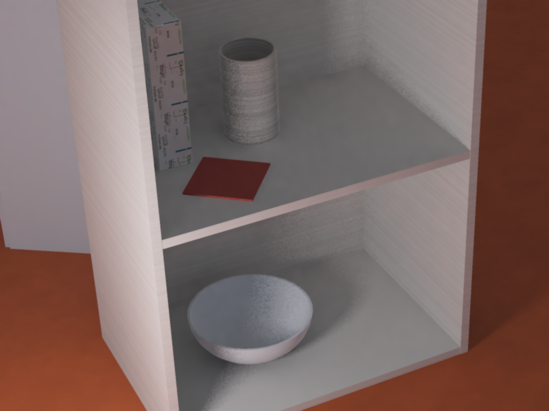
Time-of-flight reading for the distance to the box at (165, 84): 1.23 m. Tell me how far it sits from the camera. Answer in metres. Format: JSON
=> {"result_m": 1.23}
